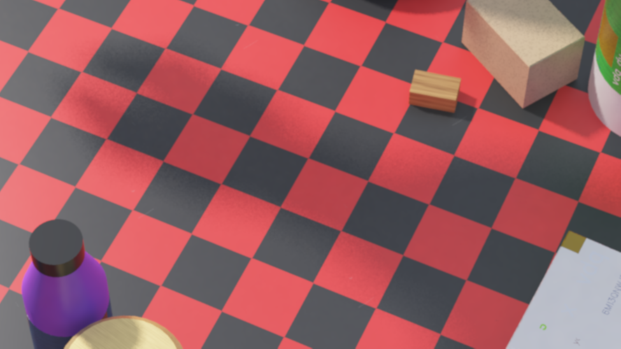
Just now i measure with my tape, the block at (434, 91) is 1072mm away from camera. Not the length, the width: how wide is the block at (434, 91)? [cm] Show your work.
Distance from the camera ≈ 107.2 cm, as given
Edge pixels: (411, 86), (458, 95)
Apparent span = √((458 − 411)² + (95 − 86)²) = 48 px
Focal length ≈ 1820 px
Real span = distance from the camera × apparent span / focal length = 107.2 × 48 / 1820 = 2.8 cm
